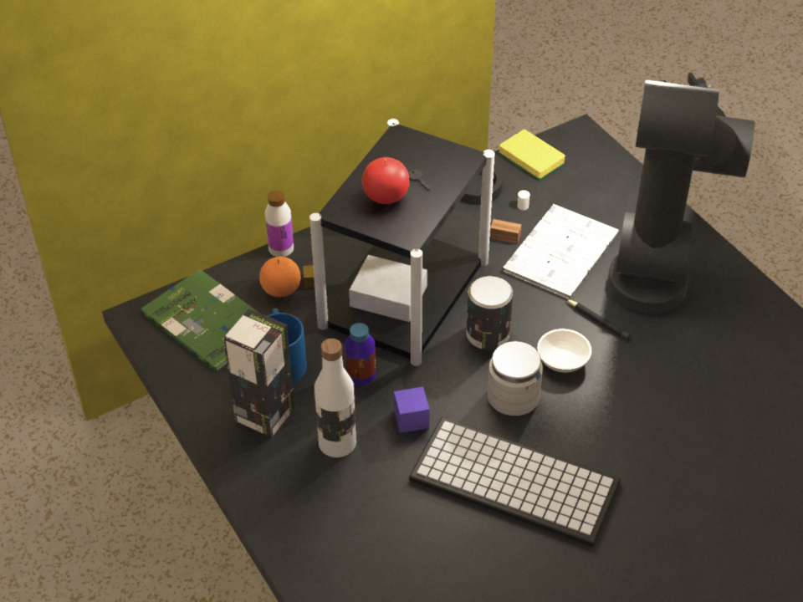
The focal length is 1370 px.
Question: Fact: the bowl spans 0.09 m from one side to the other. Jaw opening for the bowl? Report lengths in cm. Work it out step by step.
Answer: Real span = 9.0 cm (your figure)
So the width is 9.0 cm.
